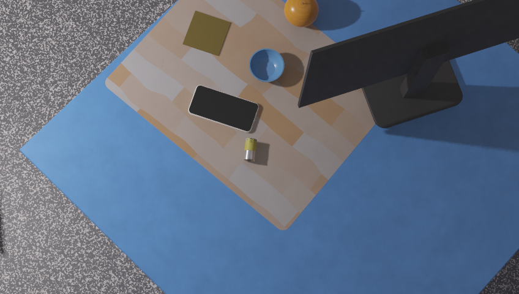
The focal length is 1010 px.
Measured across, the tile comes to 9 centimetres.
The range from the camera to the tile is 238 centimetres.
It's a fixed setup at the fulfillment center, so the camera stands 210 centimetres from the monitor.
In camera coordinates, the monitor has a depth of 210 centimetres.
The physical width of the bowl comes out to 8 centimetres.
